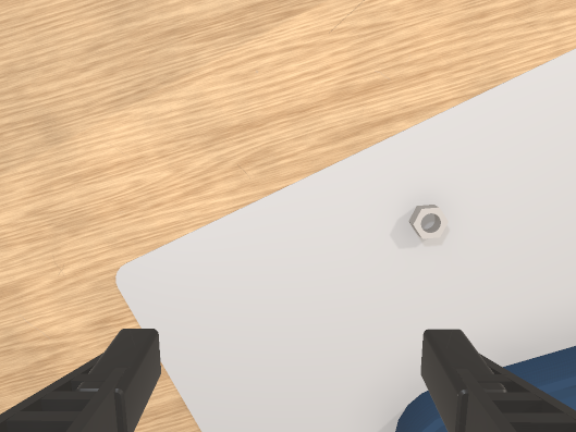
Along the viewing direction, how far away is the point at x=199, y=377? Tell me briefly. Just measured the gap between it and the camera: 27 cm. The depth of the point at x=199, y=377 is 27 cm.
